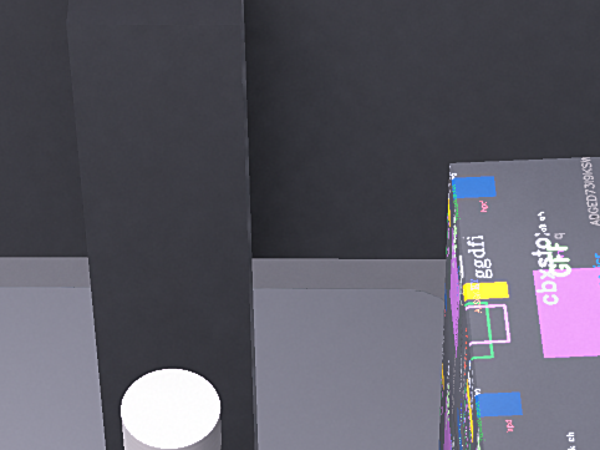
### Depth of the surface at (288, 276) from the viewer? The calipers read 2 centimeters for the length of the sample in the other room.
129.1 centimeters

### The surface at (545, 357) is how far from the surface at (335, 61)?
20.3 centimeters

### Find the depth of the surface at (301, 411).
123.3 centimeters

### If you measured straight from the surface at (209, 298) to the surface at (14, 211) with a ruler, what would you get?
7.5 centimeters

